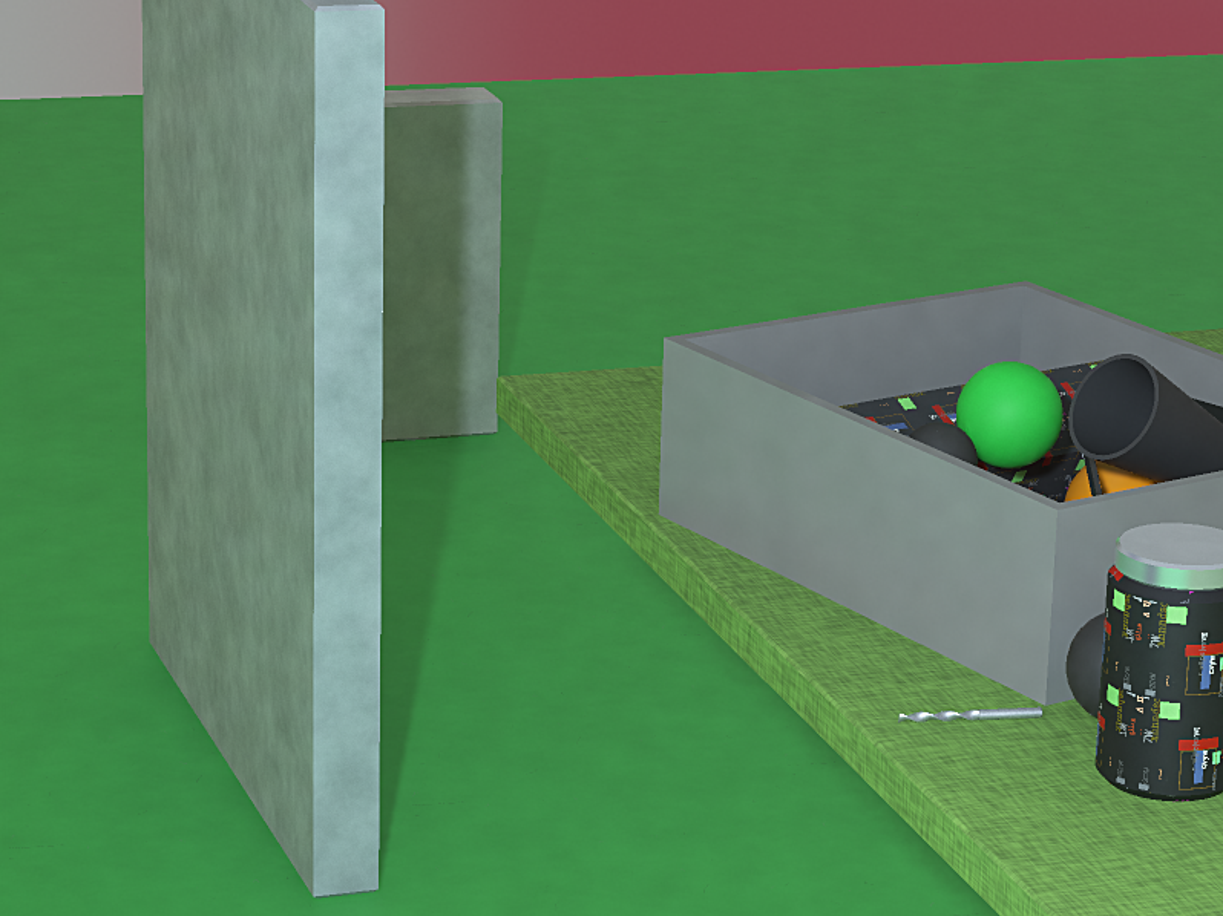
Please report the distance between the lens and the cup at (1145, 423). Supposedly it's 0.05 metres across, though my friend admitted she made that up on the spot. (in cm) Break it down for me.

Real size ≈ 6.1 cm
Edge pixels: (1119, 468), (1182, 391)
Apparent size = √((1182 - 1119)² + (468 - 391)²) = 99 px
Focal length ≈ 4120 px
Depth = focal length × real size / apparent size = 4120 × 6.1 / 99 = 253.9 cm
